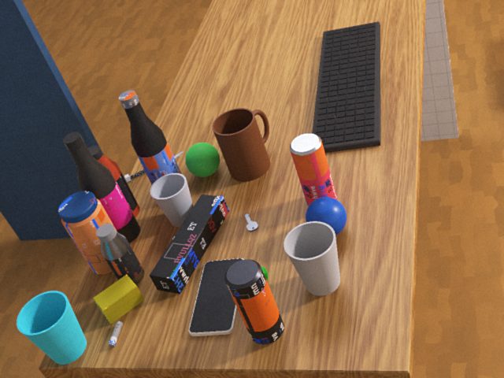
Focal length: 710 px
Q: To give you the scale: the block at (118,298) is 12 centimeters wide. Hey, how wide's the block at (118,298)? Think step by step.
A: Actual size = 12.0 cm (from the question)
Answer: 12.0 cm
